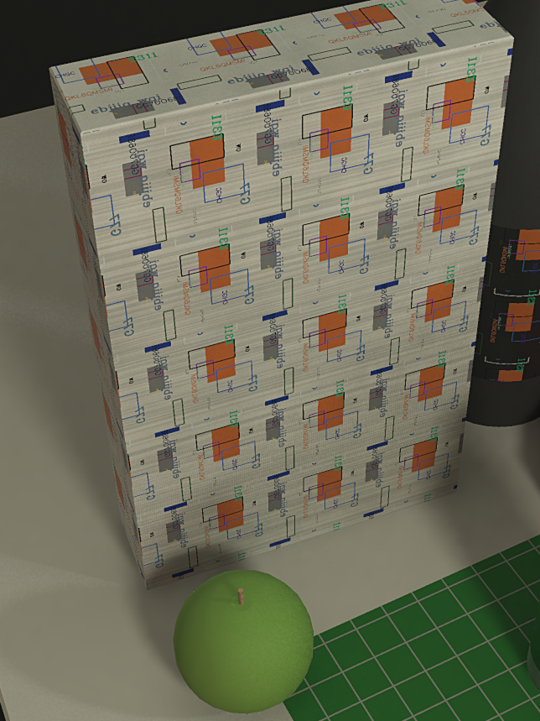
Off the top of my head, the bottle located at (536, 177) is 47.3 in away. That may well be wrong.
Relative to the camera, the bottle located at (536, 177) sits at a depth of 25.5 in.
